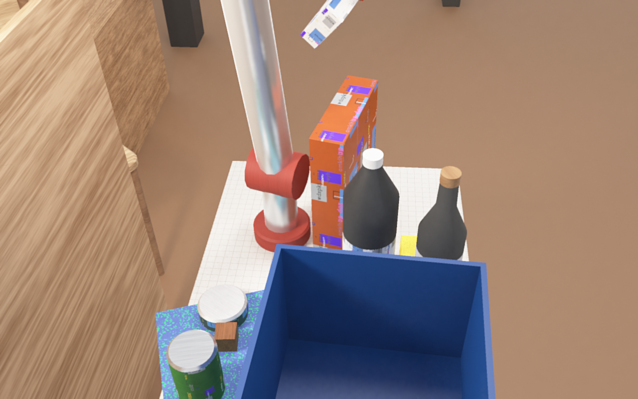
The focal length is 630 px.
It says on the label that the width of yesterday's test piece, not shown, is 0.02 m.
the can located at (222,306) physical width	0.083 m
